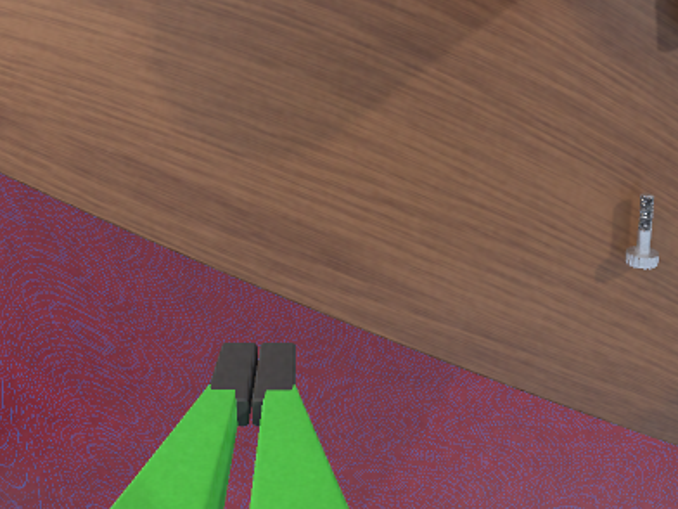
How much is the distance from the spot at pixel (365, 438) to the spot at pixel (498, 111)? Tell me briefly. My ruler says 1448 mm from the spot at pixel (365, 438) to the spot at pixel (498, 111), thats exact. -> I get 1448 mm.
